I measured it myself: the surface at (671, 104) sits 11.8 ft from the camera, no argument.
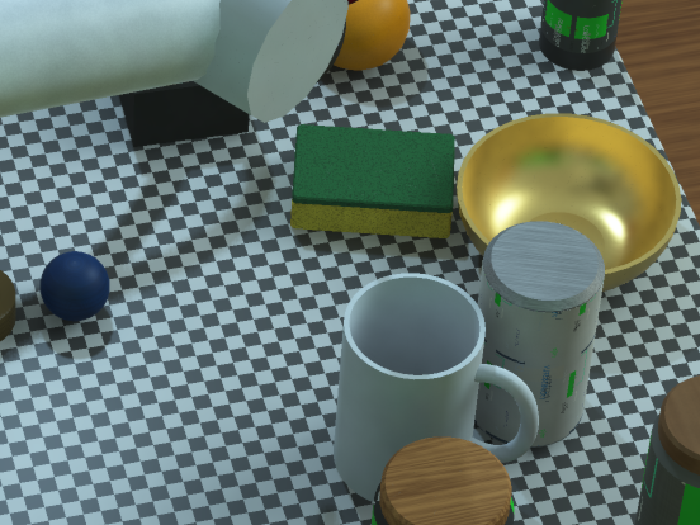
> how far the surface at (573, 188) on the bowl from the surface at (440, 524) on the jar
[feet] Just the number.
1.2
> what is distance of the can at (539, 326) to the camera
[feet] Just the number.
6.5
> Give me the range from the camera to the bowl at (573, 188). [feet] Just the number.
7.1
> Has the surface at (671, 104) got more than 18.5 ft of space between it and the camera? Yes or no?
no
